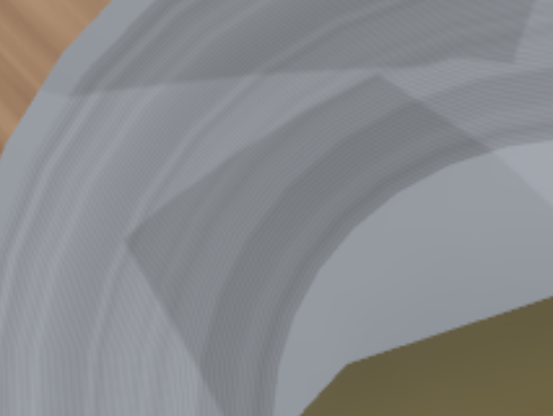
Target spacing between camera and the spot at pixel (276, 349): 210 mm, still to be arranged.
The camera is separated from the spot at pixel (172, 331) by 145 mm.
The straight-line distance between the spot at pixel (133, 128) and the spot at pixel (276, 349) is 35 mm.
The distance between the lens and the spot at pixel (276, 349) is 148 mm.
